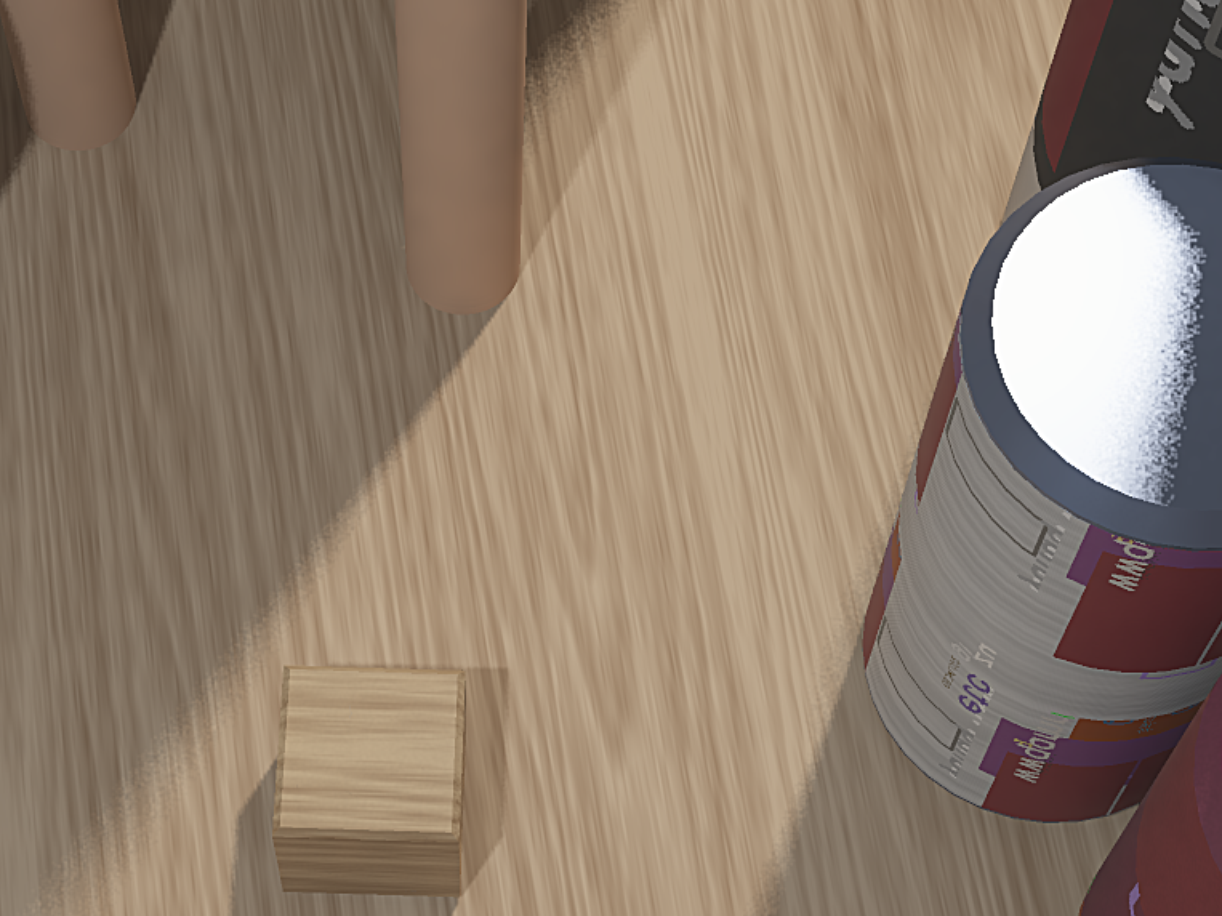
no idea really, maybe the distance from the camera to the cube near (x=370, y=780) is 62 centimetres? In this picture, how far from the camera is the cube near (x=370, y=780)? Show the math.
Actual span ≈ 3.2 cm
Edges: (276, 778), (463, 784)
Span in pixels = sqrt((463 - 276)^2 + (784 - 778)^2) = 187 px
Focal length ≈ 2790 px
Distance = focal length * actual span / span in pixels = 2790 * 3.2 / 187 = 47.7 cm
